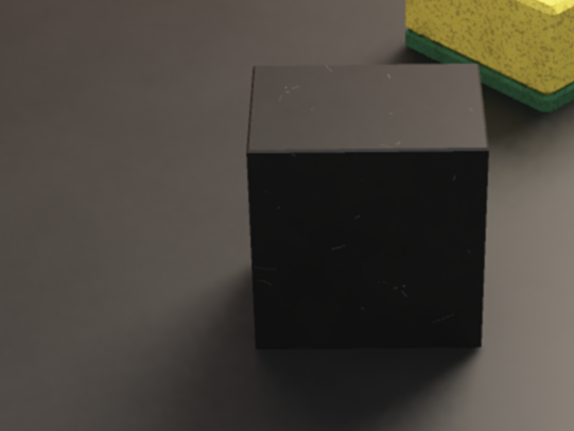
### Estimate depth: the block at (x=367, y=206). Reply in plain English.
I'd estimate 45.4 cm.

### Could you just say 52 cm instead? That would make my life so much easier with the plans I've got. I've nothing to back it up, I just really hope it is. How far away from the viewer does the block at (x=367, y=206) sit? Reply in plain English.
That's 45.4 cm.

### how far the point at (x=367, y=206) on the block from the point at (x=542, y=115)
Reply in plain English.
approx 13.5 cm

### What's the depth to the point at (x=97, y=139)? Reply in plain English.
I'd estimate 56.7 cm.

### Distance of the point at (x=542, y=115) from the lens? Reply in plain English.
Its depth is about 57.2 cm.

